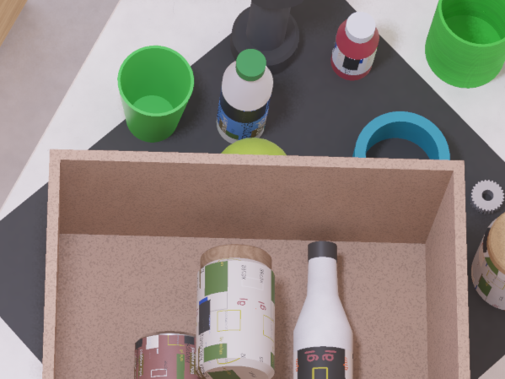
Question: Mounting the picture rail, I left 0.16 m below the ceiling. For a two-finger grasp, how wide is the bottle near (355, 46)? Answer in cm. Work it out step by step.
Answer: Distance ~ 288.5 cm
Endpoints: (335, 40), (375, 50)
Size in pixels = sqrt((375 - 335)**2 + (50 - 40)**2) = 41 px
Focal length ~ 2780 px
Physical size = distance * size in pixels / focal length = 288.5 * 41 / 2780 = 4.3 cm
